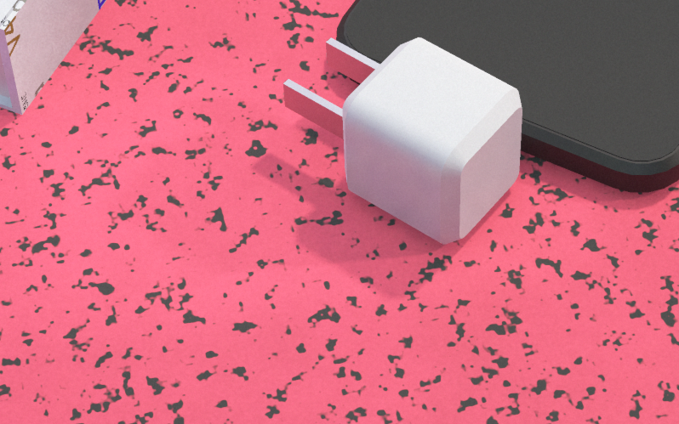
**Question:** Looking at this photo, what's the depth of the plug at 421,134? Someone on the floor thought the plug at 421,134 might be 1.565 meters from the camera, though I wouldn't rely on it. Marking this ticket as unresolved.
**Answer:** 0.391 meters

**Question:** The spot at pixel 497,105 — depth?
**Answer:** 0.394 meters

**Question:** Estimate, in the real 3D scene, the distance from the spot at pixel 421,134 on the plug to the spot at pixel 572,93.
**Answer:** 0.041 meters

